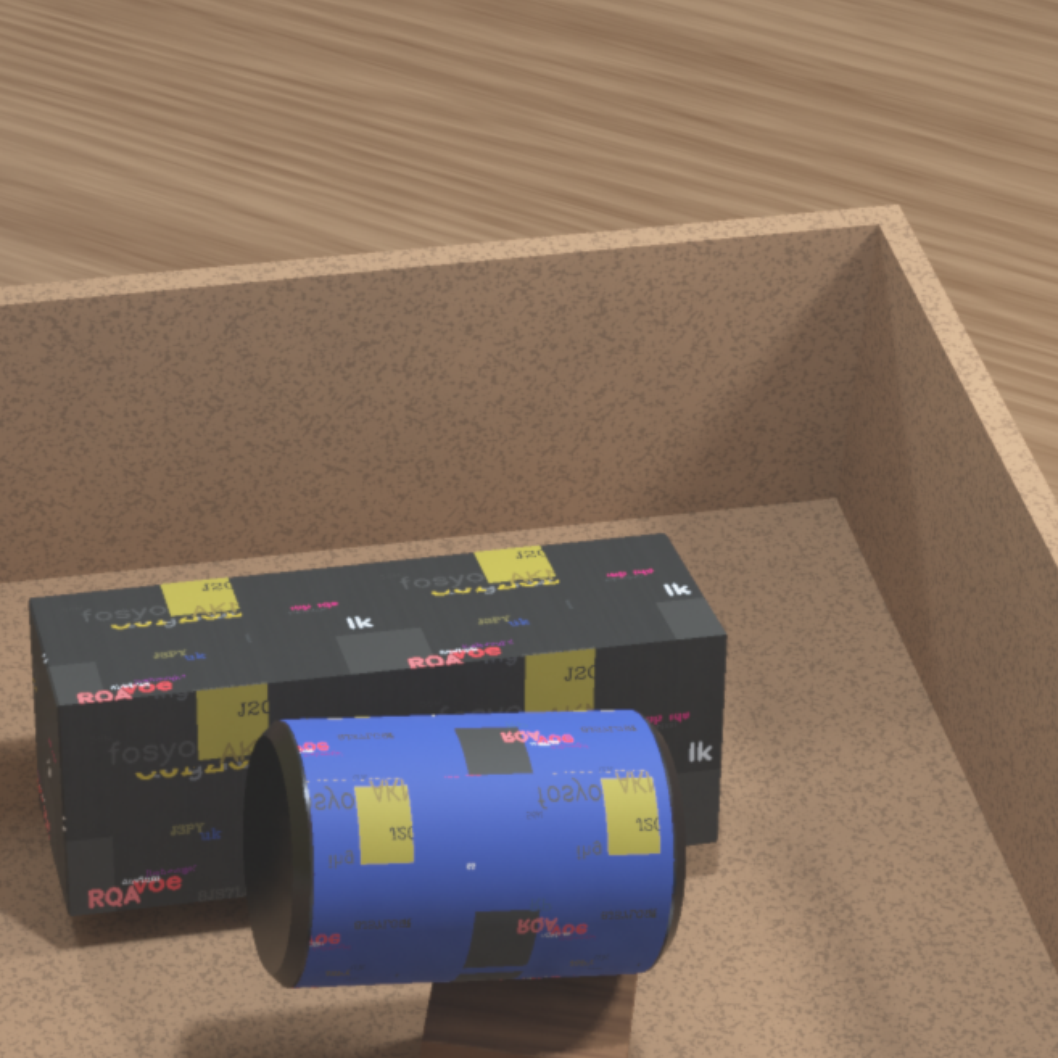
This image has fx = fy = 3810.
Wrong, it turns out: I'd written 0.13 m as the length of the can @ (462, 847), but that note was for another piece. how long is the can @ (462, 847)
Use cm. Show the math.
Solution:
Distance ≈ 105.0 cm
Edges: (243, 856), (685, 837)
Apparent span = √((685 − 243)² + (856 − 837)²) = 442 px
Actual span = distance × apparent span / focal length = 105.0 × 442 / 3810 = 12.2 cm
